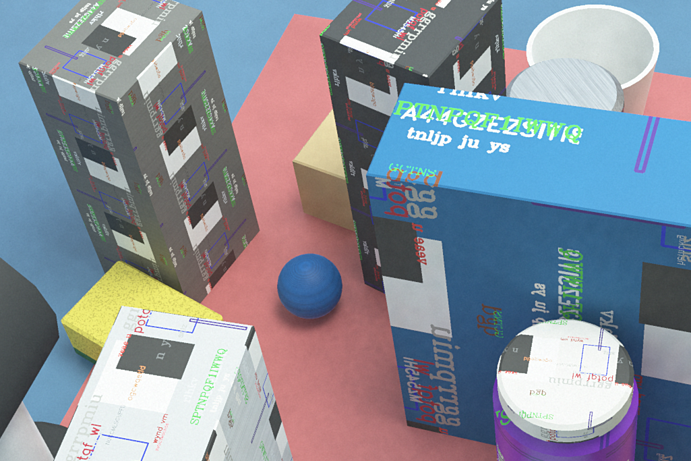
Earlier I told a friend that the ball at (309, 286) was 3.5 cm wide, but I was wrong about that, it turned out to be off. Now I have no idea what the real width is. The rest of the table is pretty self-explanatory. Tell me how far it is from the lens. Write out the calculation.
Actual size: about 3.9 cm
Opposite edges: (277, 286), (342, 286)
Size in the image = 342 - 277 = 65 px
Focal length: about 1420 px
Distance from the camera = focal length * actual size / size in the image = 1420 * 3.9 / 65 = 85.2 cm
